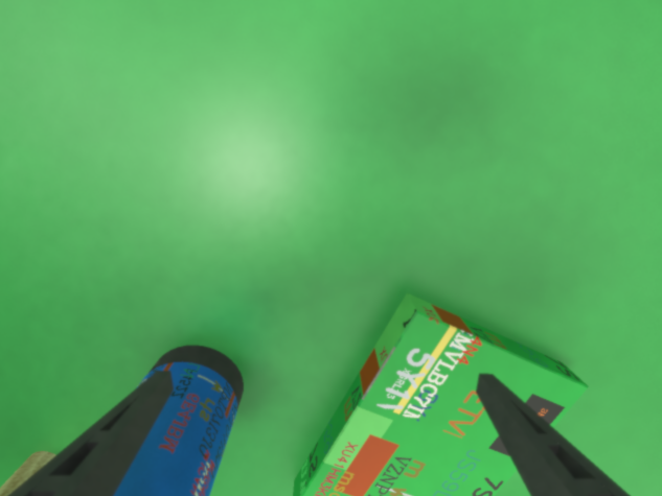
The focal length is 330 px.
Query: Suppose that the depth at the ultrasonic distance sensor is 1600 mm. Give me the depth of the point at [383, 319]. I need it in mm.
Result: around 177 mm
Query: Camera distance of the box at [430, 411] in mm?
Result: around 171 mm
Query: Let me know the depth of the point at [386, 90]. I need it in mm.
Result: around 142 mm
